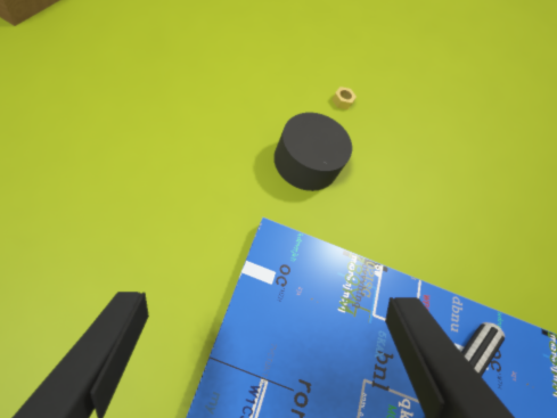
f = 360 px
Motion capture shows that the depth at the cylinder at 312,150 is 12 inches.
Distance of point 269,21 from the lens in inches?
16.7
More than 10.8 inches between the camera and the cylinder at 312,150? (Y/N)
Y
